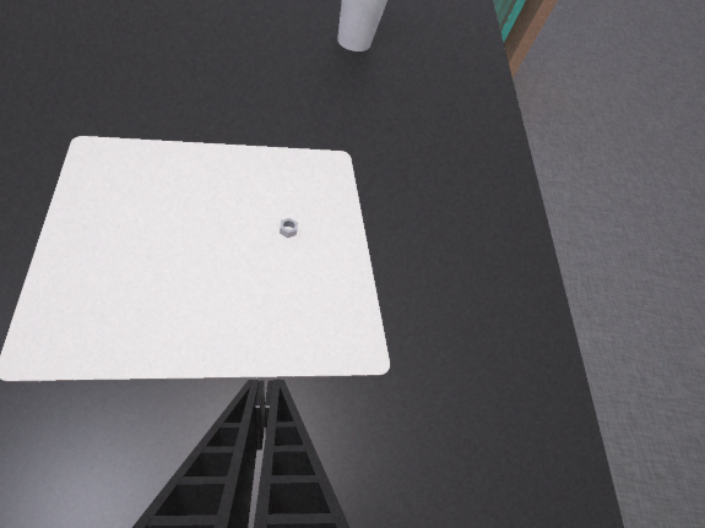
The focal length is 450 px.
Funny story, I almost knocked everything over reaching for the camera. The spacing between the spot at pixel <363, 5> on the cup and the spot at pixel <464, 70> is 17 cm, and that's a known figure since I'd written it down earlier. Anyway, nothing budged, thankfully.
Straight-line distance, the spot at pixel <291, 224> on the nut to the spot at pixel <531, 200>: 27.1 cm.
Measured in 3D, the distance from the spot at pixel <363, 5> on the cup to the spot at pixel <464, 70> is 17 cm.
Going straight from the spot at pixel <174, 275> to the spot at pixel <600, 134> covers 236.3 cm.
